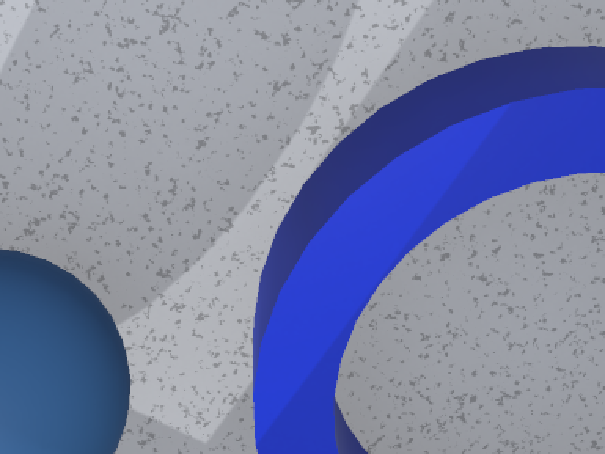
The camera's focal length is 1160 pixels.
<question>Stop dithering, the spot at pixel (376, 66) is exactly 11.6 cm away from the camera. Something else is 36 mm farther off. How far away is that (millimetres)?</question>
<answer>152 mm.</answer>
